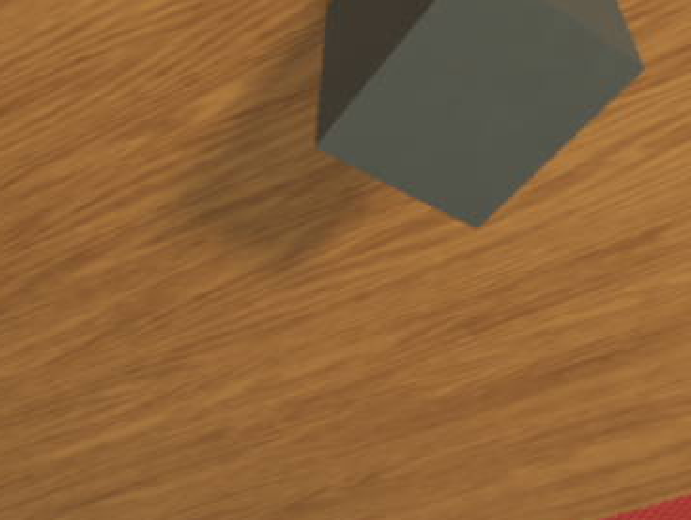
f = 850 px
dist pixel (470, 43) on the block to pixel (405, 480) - 30.7 cm
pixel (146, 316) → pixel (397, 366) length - 10.5 cm
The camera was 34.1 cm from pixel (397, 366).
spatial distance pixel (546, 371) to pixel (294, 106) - 16.3 cm
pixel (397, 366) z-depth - 34.1 cm
